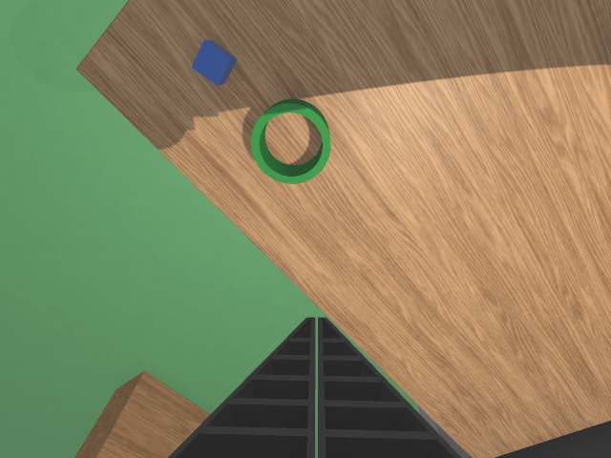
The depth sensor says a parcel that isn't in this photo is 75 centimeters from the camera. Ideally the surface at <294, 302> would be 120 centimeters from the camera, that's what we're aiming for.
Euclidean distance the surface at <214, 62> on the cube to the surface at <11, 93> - 132.1 centimeters
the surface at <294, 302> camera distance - 160.3 centimeters
